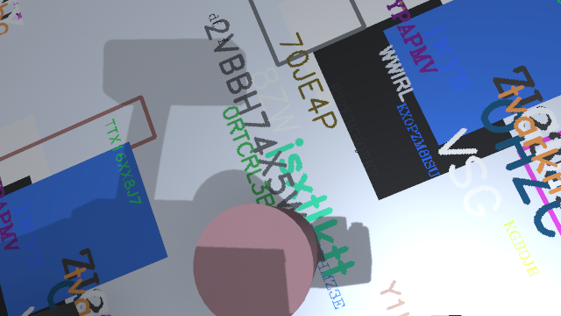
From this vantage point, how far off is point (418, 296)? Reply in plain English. Looks like 18.3 cm.
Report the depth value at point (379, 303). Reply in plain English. 18.4 cm.
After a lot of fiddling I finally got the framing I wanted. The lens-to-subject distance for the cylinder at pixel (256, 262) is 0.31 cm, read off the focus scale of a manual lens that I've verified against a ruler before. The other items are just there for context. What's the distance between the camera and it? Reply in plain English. I think there's been a mix-up: it looks like 13.5 cm, not 0.31 cm.
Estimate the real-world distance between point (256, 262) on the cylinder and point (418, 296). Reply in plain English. I get 8.9 cm.
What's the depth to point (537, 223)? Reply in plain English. Somewhere near 18.1 cm.
